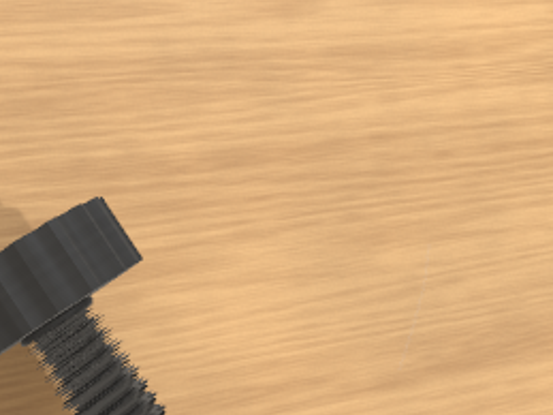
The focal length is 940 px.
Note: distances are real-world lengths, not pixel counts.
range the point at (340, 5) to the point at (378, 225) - 7 cm.
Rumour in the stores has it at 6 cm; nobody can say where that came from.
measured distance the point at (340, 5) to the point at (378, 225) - 7 cm.
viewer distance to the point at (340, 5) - 29 cm.
